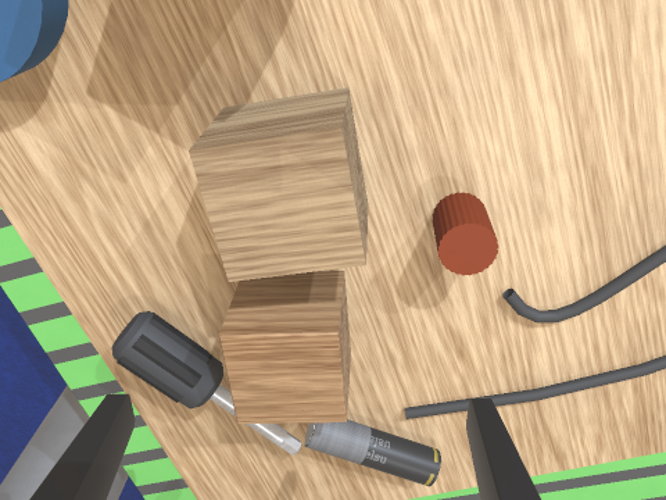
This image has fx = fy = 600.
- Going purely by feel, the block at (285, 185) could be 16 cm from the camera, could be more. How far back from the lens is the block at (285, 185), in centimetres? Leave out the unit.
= 18.6
